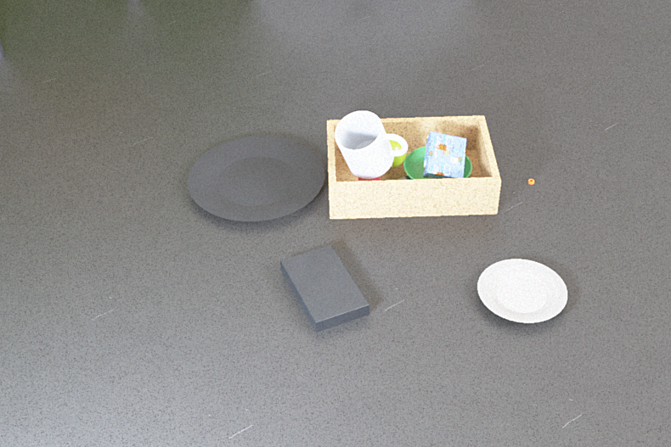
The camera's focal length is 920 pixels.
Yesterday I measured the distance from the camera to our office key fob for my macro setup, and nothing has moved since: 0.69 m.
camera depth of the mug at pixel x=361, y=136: 1.67 m
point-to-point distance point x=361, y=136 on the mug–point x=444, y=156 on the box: 0.16 m
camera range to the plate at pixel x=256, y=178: 1.73 m
